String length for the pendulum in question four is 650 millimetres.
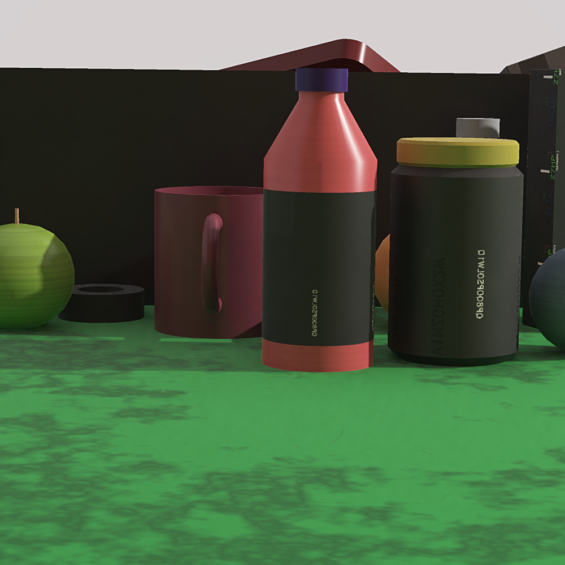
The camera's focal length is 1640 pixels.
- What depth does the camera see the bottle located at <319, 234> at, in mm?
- 917 millimetres
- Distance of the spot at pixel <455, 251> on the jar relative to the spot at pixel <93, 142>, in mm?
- 342 millimetres
